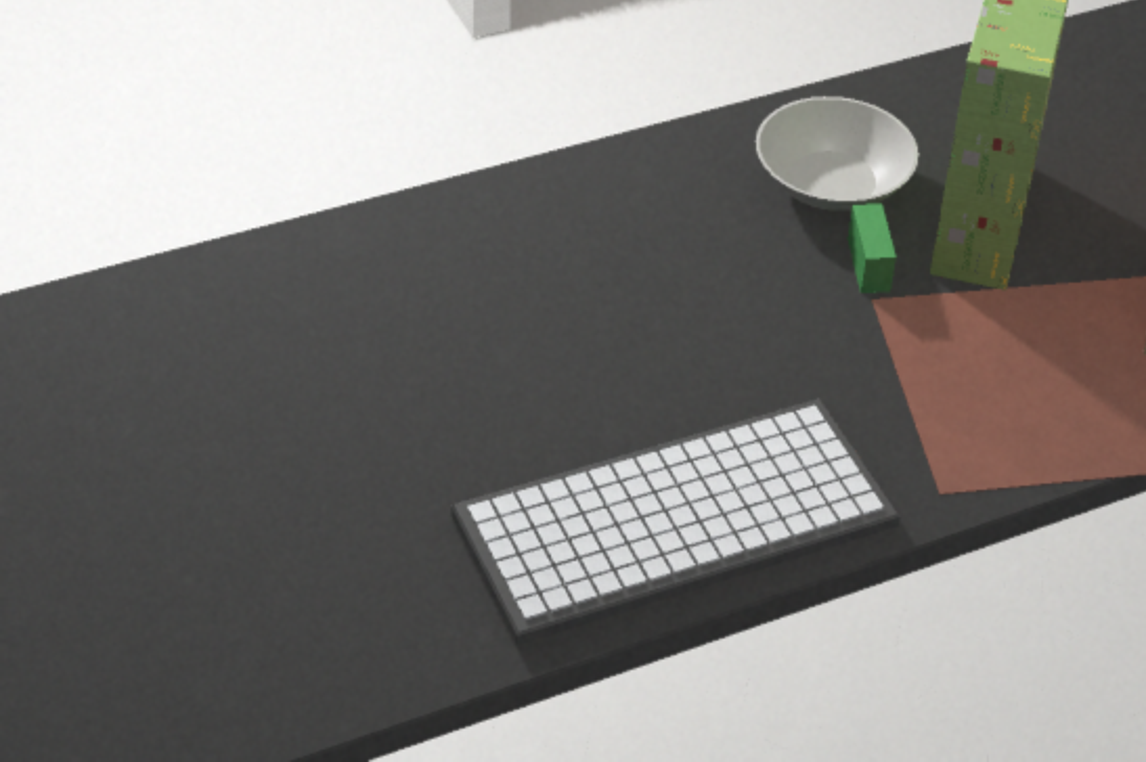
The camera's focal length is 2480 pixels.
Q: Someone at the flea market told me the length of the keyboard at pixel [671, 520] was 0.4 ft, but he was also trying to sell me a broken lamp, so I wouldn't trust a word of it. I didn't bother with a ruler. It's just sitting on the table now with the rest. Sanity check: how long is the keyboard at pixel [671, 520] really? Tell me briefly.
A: Somewhere around 1 ft.
